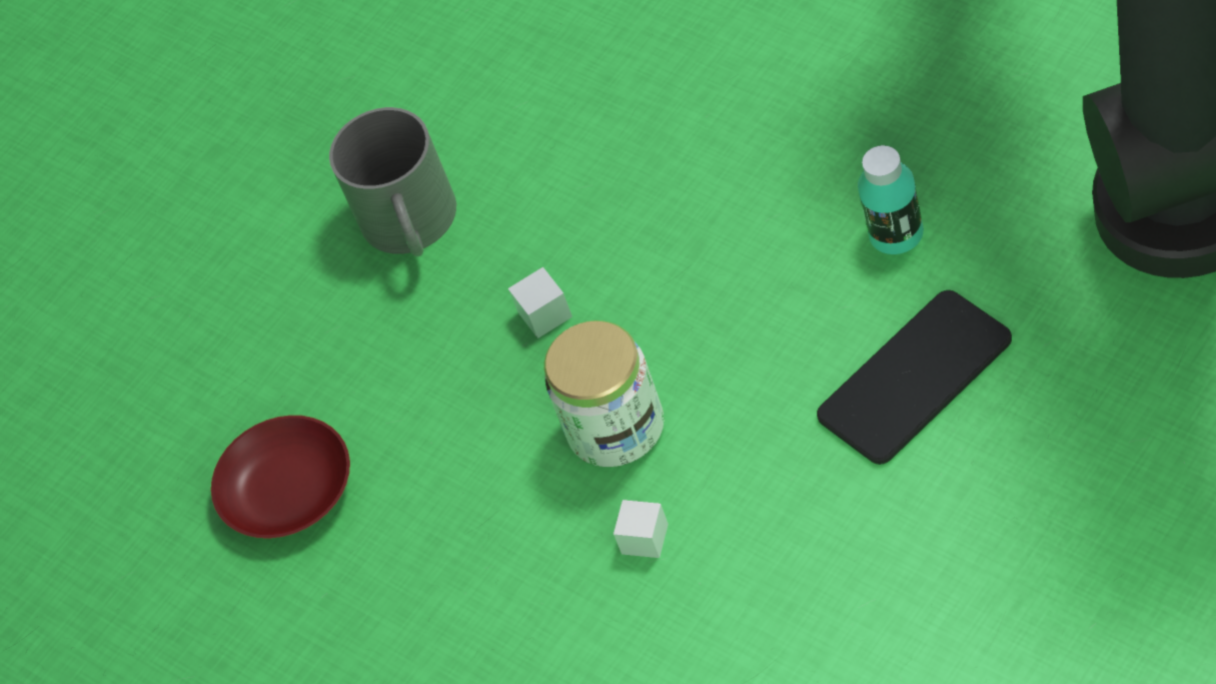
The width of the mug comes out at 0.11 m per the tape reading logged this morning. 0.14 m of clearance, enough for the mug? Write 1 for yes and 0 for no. 1
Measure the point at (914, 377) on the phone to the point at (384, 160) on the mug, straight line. I get 0.67 m.
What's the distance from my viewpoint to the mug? 3.17 m.
